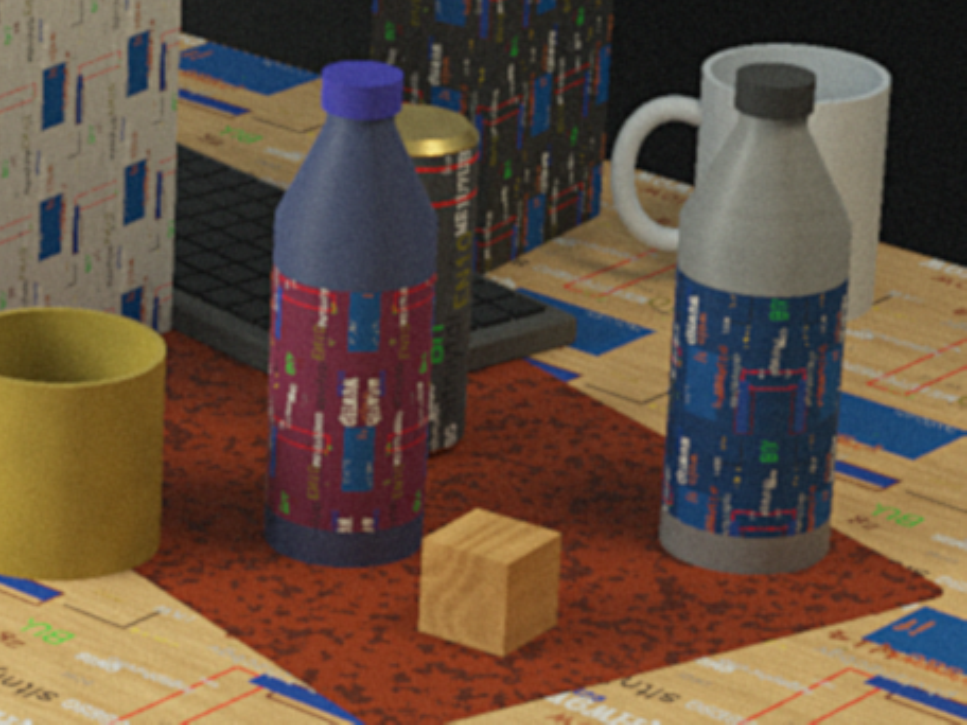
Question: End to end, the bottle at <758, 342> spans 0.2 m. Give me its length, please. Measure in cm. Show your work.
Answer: Actual span: about 20.0 cm (from the question)
No estimate is needed, so the answer is 20.0 cm.
